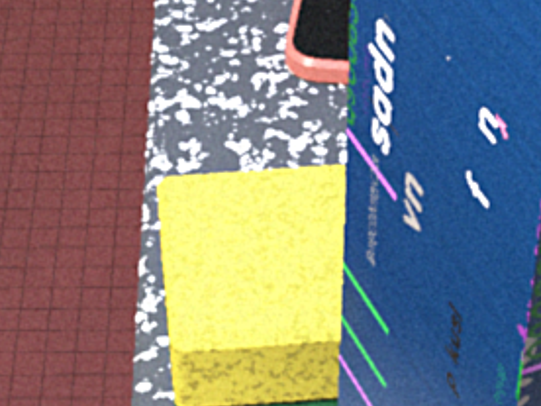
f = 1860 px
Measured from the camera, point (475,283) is 304 mm away.
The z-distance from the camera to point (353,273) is 358 mm.
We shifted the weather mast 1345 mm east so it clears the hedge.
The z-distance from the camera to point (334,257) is 444 mm.
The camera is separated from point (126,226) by 1444 mm.
